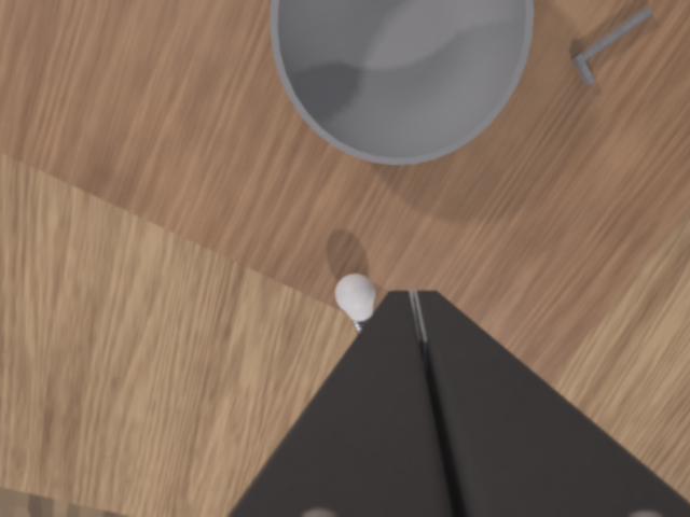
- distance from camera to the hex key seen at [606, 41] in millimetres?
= 196
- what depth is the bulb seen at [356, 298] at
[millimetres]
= 228
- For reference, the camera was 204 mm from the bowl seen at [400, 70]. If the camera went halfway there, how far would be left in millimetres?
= 102
